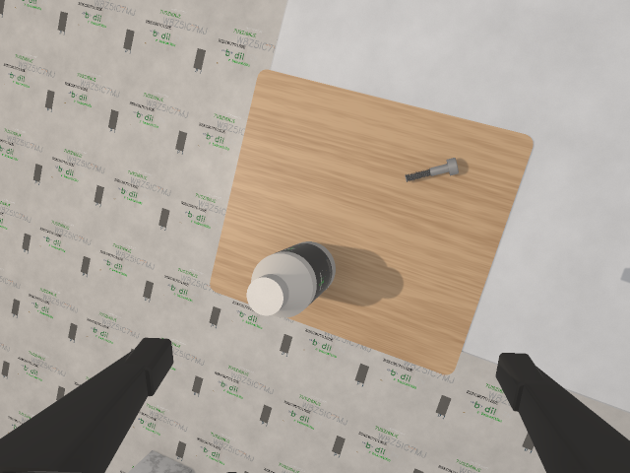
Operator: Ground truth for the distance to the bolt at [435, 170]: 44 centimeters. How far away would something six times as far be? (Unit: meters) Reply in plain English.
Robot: That would be 2.64m.
